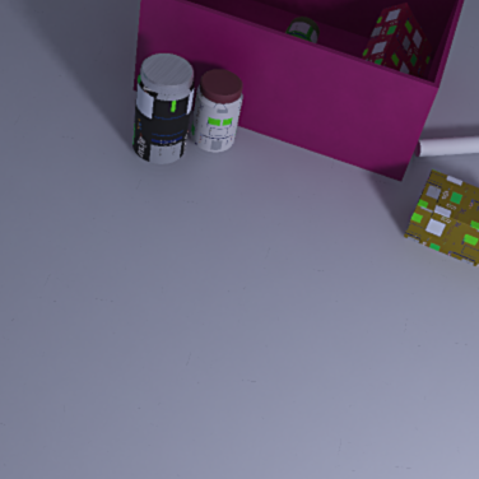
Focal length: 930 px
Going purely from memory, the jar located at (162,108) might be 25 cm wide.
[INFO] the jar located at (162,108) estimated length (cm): 14.6
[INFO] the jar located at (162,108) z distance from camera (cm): 115.7
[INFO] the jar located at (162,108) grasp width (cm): 7
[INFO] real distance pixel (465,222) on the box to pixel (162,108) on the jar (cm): 40.5
